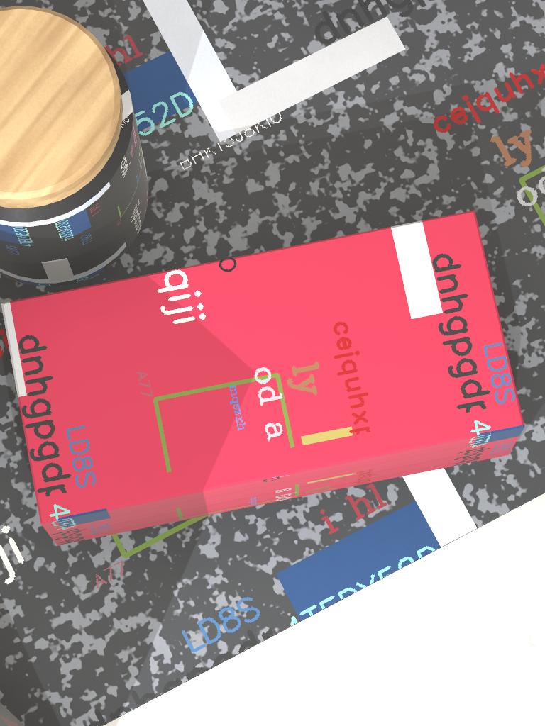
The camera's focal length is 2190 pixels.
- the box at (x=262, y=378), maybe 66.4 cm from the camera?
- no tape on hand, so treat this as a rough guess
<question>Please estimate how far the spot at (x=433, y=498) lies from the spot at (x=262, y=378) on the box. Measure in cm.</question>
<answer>9.8 cm</answer>
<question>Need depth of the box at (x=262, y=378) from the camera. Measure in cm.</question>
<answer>81.8 cm</answer>
